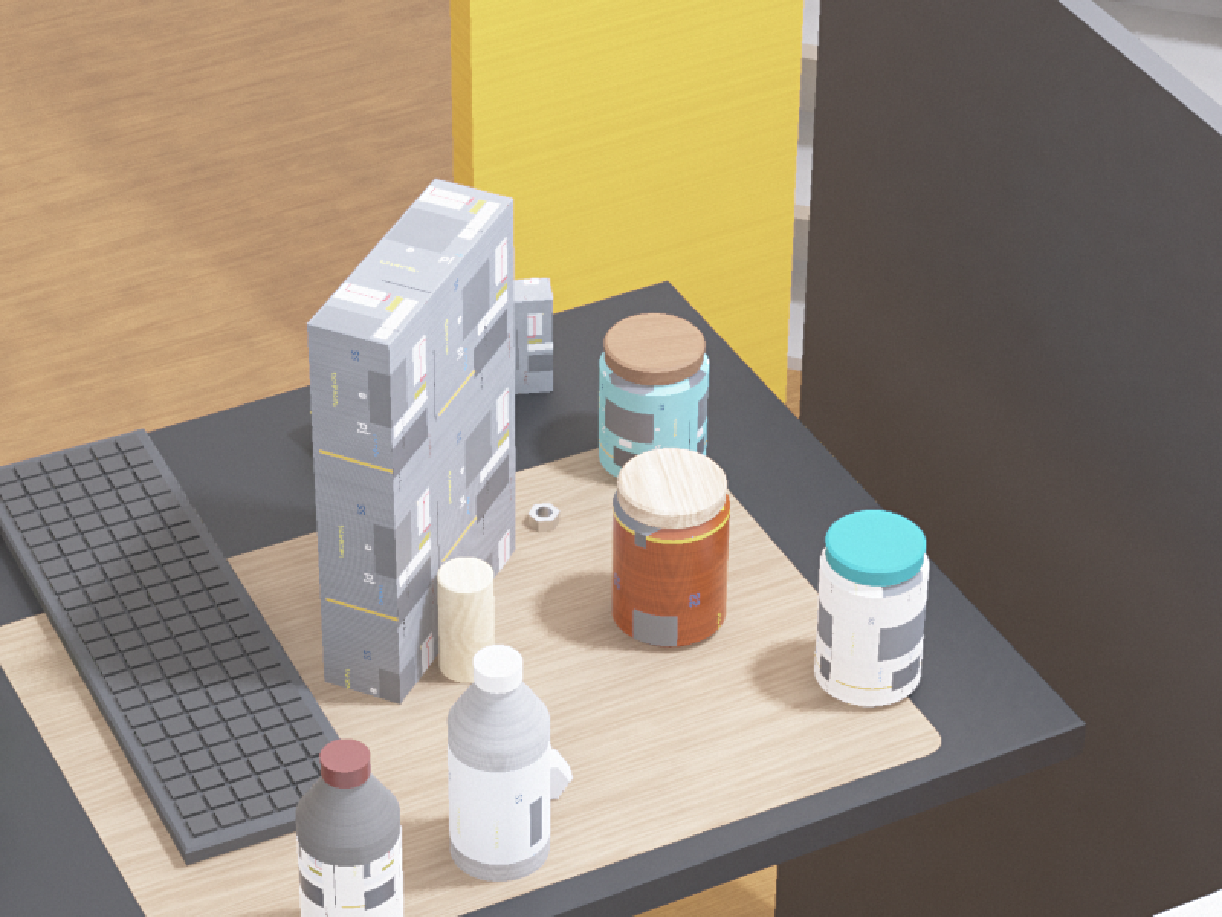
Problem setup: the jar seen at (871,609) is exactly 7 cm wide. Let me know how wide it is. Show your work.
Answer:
Physical size = 7.0 cm (given)
So the width is 7.0 cm.
